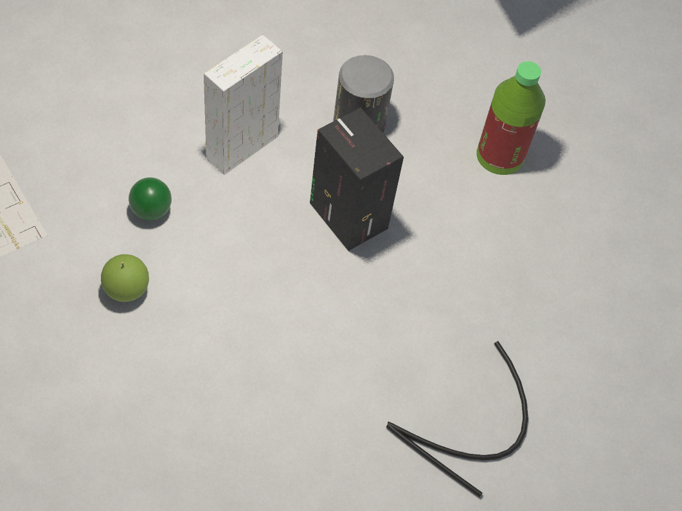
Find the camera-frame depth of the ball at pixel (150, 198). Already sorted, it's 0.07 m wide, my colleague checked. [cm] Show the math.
Actual size = 7.0 cm (your figure)
Edges: (128, 198), (171, 198)
Size in pixels = 171 − 128 = 43 px
Focal length ≈ 1140 px
Distance from the camera = focal length × actual size ÷ size in pixels = 1140 × 7.0 ÷ 43 = 185.6 cm
